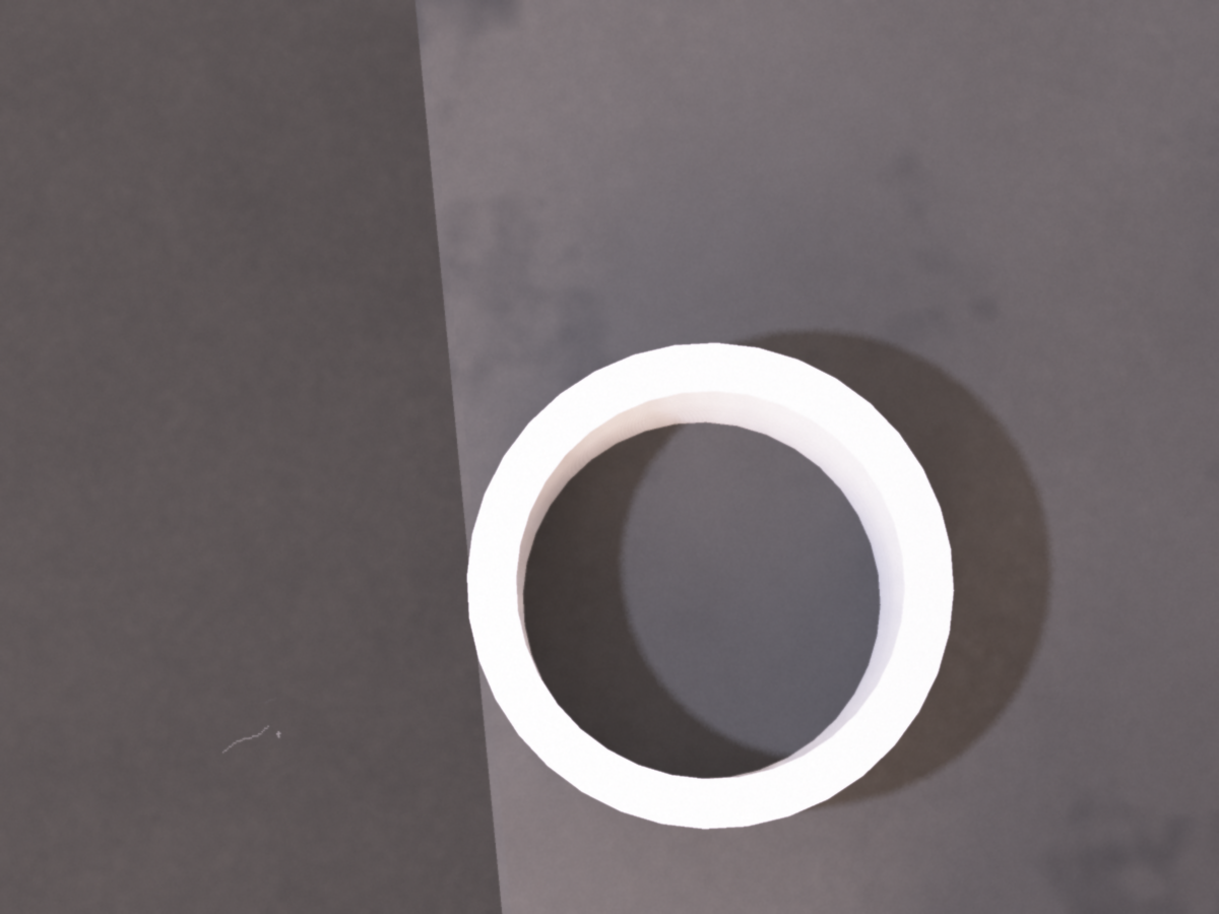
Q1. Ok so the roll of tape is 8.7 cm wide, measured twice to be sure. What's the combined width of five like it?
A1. 43.5 cm

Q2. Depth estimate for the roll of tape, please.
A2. 50.2 cm

